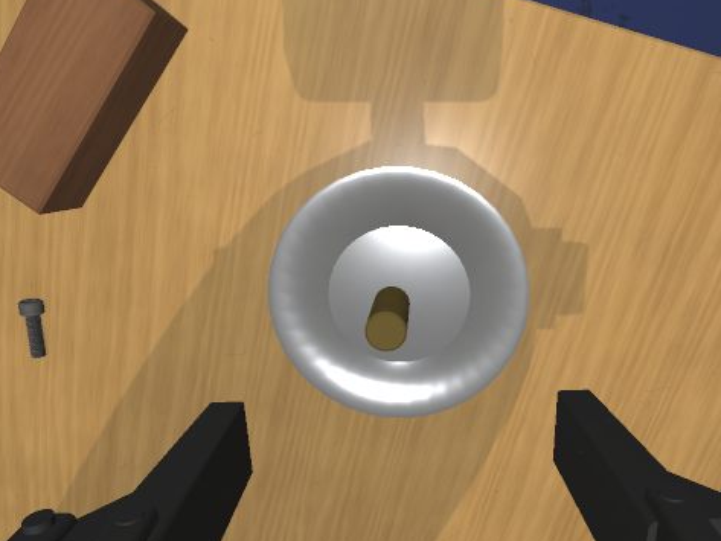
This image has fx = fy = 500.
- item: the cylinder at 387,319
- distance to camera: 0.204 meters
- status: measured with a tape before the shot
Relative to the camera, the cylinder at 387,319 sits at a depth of 0.204 meters.
